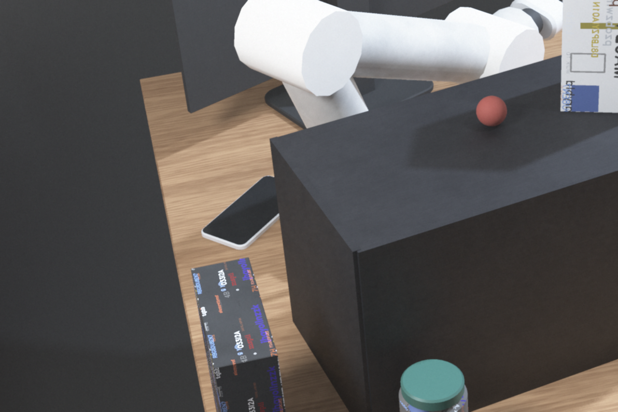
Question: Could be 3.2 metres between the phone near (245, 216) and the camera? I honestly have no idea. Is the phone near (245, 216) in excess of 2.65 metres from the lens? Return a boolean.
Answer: False

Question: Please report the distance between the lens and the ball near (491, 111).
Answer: 1.44 metres, roughly.

